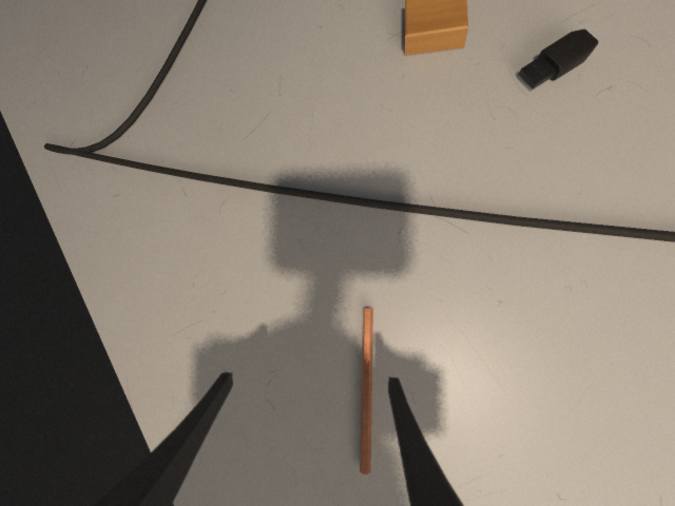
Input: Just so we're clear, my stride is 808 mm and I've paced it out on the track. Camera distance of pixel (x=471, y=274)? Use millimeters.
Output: 153
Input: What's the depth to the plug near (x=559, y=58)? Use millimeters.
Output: 156
